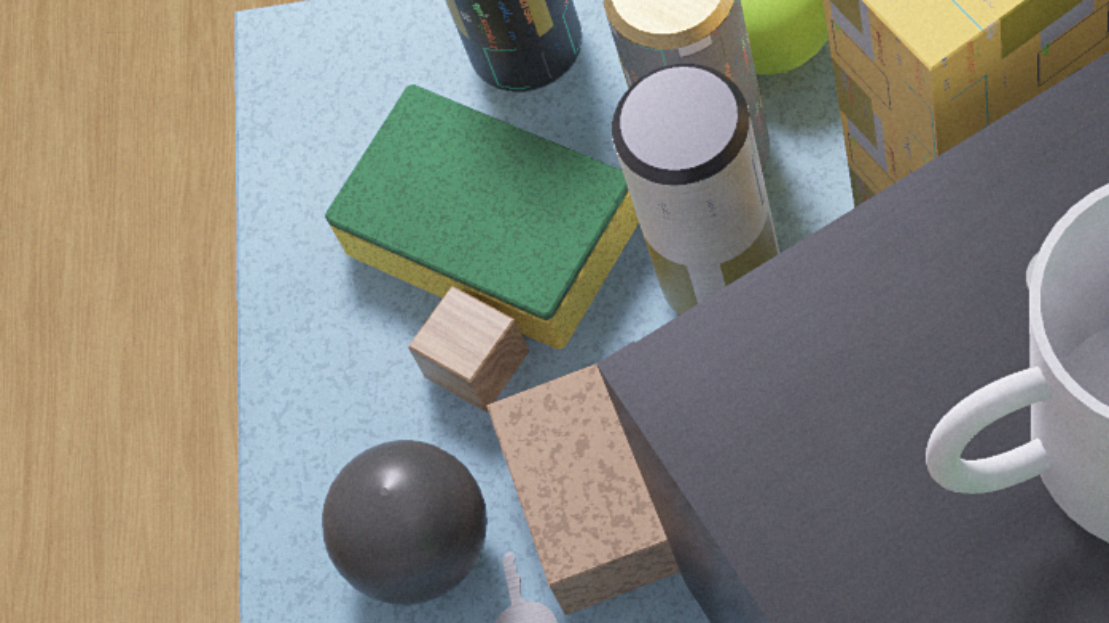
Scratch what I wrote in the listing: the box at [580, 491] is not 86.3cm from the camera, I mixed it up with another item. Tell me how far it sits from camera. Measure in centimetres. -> It's roughly 96.6cm from the lens.
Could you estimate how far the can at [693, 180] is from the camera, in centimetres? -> Estimated at 90.9cm.
